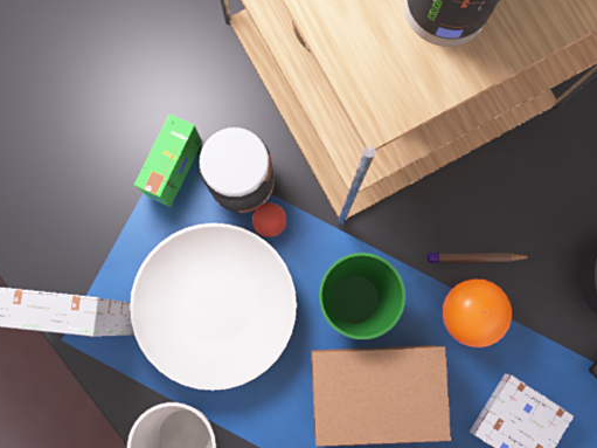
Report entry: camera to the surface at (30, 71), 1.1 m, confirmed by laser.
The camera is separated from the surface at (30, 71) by 1.1 m.
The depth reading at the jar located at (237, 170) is 0.946 m.
